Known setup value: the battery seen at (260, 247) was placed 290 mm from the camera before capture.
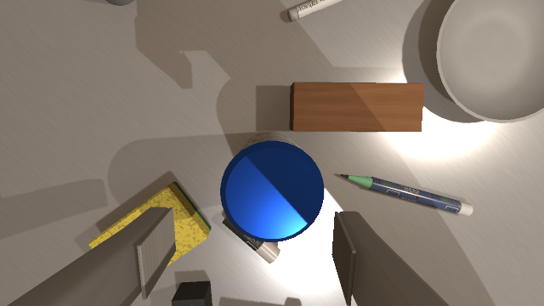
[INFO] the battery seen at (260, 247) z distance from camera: 290 mm
